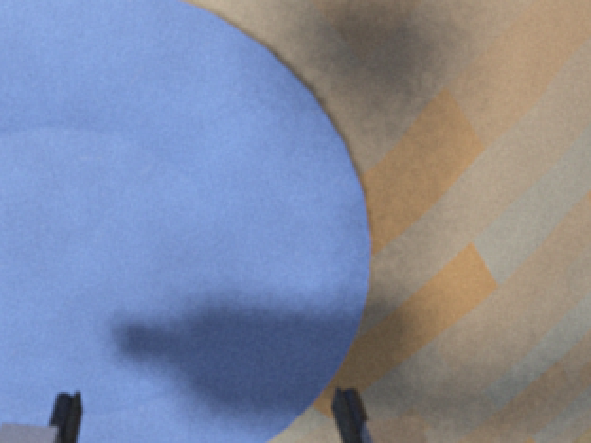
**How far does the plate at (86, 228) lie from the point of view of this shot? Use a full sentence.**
The range from the camera to the plate at (86, 228) is 0.173 m.

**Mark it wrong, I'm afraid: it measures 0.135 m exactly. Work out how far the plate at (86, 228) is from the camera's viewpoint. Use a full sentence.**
The camera is separated from the plate at (86, 228) by 0.135 m.

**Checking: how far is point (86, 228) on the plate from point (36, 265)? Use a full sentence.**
From point (86, 228) on the plate to point (36, 265) it is 0.022 m.

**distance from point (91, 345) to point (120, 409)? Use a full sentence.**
A string stretched from point (91, 345) to point (120, 409) would measure 0.034 m.

